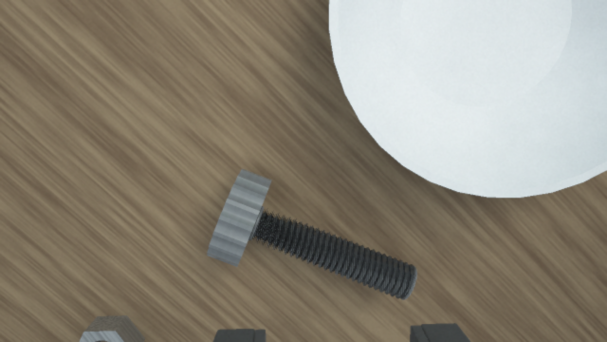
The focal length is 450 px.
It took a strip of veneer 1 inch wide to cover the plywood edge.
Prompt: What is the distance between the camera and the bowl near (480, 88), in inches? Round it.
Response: 7 inches.

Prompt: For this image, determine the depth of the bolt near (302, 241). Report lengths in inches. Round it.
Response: 7 inches.

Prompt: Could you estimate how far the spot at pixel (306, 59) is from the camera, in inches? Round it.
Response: 8 inches.

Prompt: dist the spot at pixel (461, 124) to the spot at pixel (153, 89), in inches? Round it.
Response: 5 inches.

